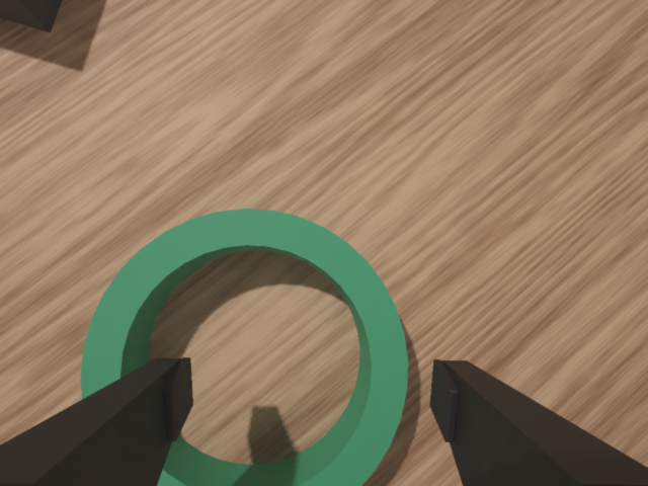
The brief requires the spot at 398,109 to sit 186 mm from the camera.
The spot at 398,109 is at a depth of 166 mm.
